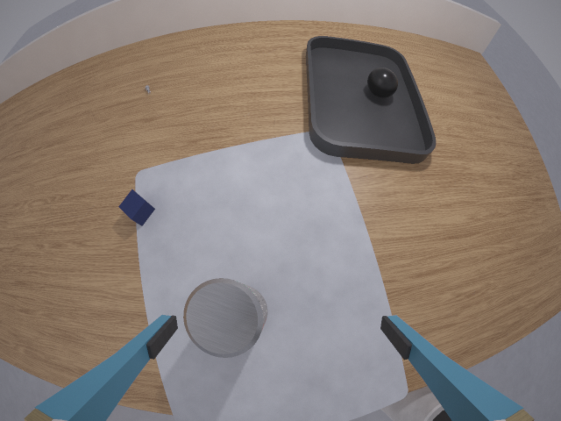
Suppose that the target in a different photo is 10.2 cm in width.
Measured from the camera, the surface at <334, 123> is 39.1 cm away.
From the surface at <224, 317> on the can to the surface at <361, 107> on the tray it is 39.1 cm.
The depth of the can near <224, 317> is 18.3 cm.
